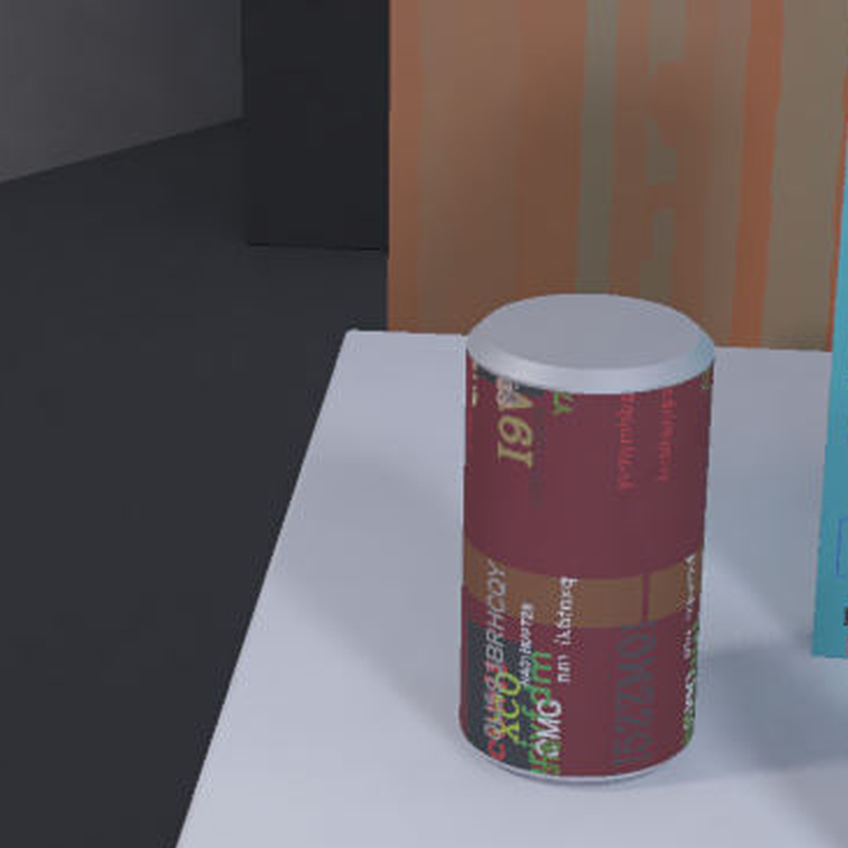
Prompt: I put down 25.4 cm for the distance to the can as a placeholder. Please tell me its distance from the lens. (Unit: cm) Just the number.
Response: 80

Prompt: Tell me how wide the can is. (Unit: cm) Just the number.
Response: 6.4

